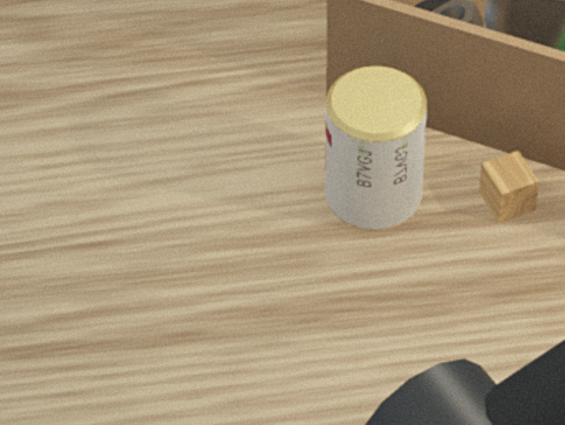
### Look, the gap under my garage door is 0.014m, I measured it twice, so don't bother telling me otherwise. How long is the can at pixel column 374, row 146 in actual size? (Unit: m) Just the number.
0.12

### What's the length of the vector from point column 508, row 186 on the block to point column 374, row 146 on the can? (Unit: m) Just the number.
0.12

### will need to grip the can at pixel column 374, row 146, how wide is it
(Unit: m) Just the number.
0.07

